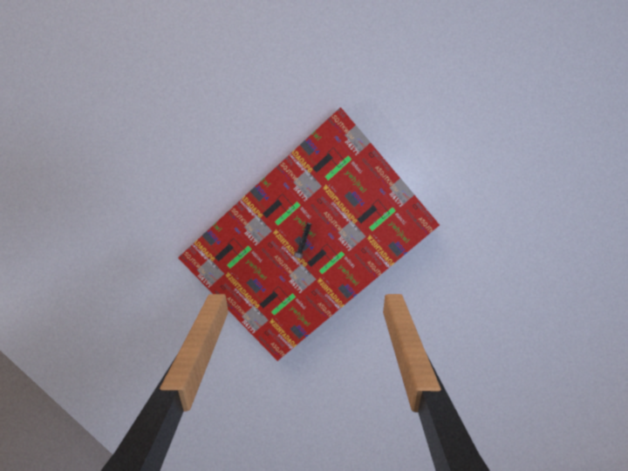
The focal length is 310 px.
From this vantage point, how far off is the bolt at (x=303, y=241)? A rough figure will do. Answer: about 30 cm
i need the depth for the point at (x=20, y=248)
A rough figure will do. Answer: about 33 cm
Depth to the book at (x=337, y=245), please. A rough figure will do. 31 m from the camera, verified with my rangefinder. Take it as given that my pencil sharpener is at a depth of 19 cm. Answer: Roughly 31 cm. The 31 m figure must have the wrong number or unit.
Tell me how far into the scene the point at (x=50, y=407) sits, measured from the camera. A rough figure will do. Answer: about 51 cm
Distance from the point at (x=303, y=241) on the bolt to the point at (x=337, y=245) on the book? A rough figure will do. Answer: about 3 cm
